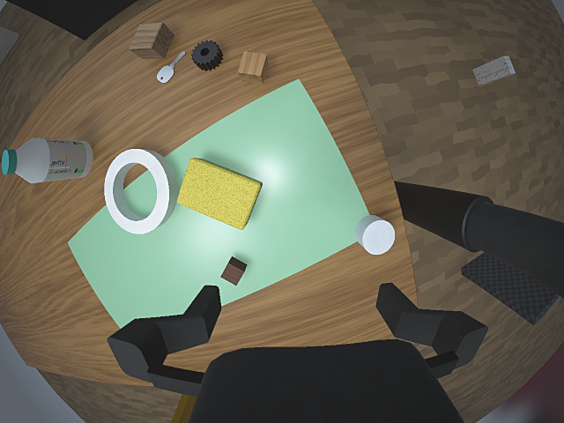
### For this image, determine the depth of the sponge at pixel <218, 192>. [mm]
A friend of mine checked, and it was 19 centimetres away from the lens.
190 mm

